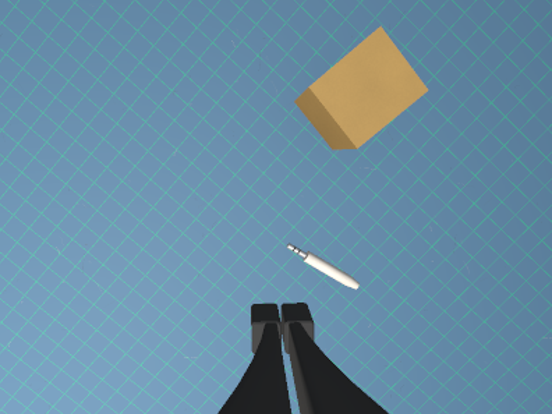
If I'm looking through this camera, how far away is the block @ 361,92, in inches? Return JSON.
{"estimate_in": 7.1}
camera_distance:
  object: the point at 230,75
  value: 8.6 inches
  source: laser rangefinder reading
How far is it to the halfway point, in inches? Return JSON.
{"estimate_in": 4.3}
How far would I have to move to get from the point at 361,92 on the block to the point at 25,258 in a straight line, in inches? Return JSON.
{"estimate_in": 8.9}
